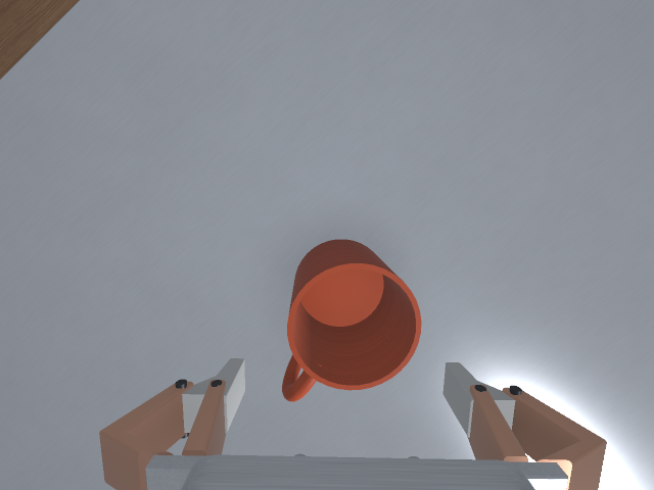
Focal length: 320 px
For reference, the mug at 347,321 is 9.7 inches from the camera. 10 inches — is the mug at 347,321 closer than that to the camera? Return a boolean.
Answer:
True
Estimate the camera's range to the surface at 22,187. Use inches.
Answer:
The surface at 22,187 is at a depth of 8.7 inches.
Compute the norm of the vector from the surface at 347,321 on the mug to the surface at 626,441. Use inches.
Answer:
The segment joining the surface at 347,321 on the mug and the surface at 626,441 has a length of 10.9 inches.
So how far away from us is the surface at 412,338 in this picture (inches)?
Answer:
Relative to the camera, the surface at 412,338 sits at a depth of 6.8 inches.
